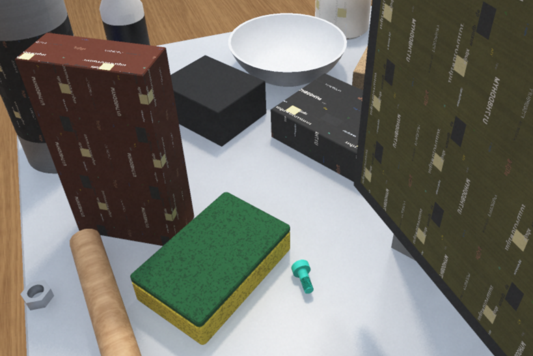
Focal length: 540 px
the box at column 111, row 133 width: 10 centimetres
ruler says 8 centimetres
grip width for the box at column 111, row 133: 8 centimetres
